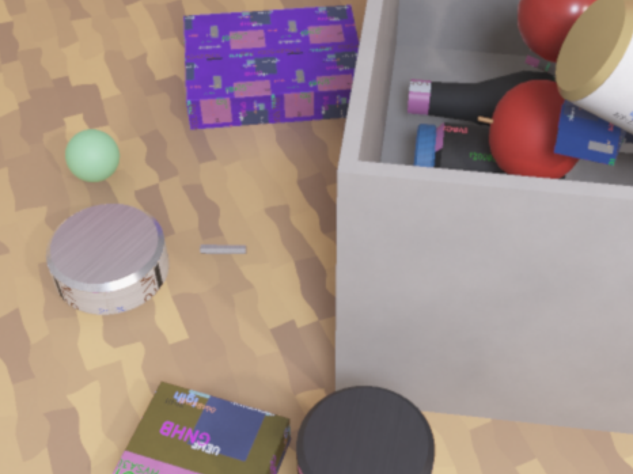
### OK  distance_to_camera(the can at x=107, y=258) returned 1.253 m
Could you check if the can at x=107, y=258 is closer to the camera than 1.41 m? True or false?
true

